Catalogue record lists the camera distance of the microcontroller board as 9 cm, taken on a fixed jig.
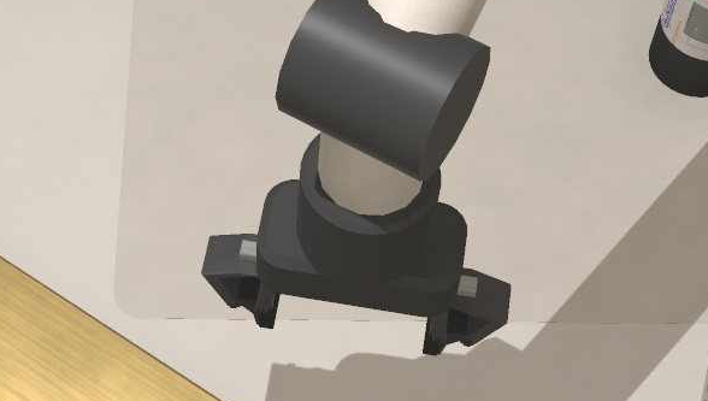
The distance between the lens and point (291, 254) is 80.3 cm.
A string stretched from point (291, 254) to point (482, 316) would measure 10.7 cm.
